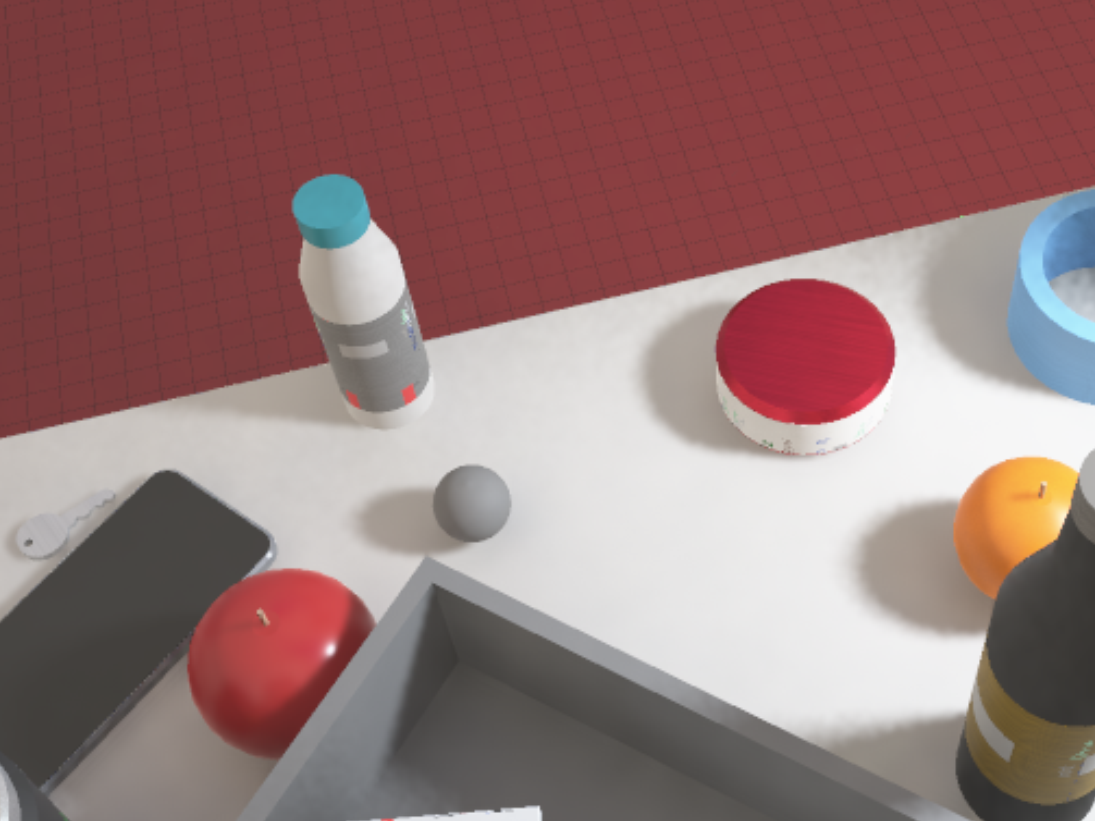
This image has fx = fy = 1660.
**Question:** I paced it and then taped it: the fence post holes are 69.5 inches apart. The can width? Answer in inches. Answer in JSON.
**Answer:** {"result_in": 3.2}

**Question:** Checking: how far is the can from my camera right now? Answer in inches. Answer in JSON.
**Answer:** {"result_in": 30.5}

